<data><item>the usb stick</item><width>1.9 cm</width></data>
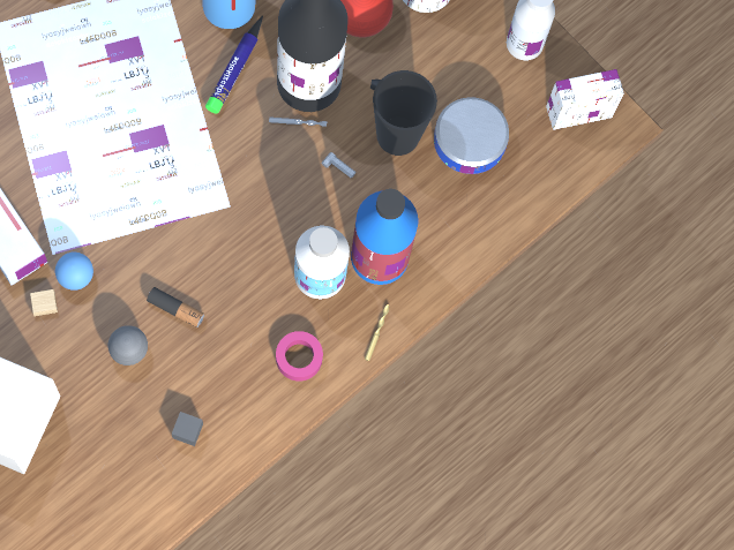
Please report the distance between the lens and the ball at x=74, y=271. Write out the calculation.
Actual size ≈ 4.1 cm
Opposite edges: (55, 271), (92, 271)
Size in pixels = 92 - 55 = 37 px
Focal length ≈ 1920 px
Depth = focal length · actual size / size in pixels = 1920 · 4.1 / 37 = 212.8 cm
